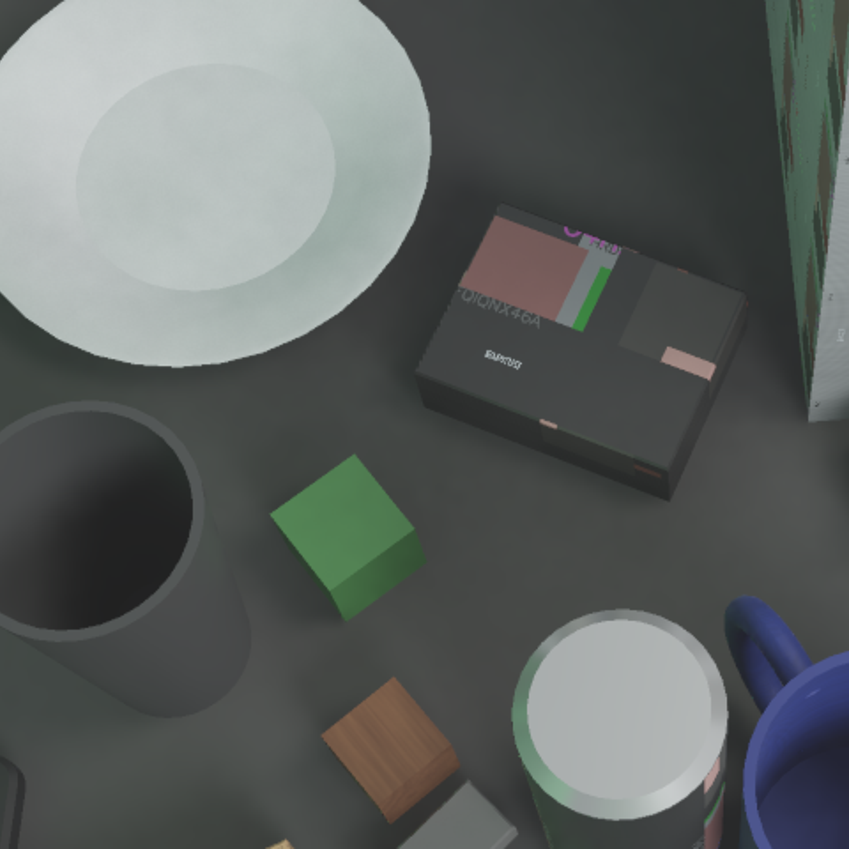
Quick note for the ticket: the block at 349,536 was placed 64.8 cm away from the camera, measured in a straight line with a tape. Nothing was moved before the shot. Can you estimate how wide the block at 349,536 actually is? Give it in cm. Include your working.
Distance from the camera ≈ 64.8 cm (given)
Opposite edges: (306, 569), (393, 504)
Span in pixels = √((393 - 306)² + (569 - 504)²) = 109 px
Focal length ≈ 2150 px
Physical span = distance from the camera · span in pixels / focal length = 64.8 · 109 / 2150 = 3.3 cm
